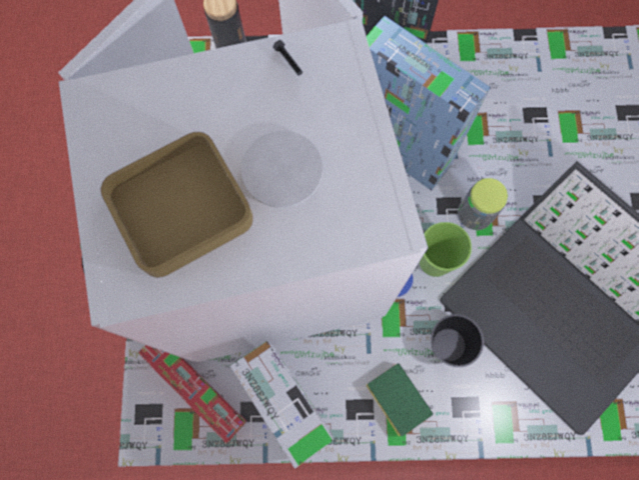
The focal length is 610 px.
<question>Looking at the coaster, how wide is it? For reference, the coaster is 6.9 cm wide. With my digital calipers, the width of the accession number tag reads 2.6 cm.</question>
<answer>6.9 cm</answer>
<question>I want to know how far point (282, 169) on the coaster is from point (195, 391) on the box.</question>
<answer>About 42.5 cm</answer>
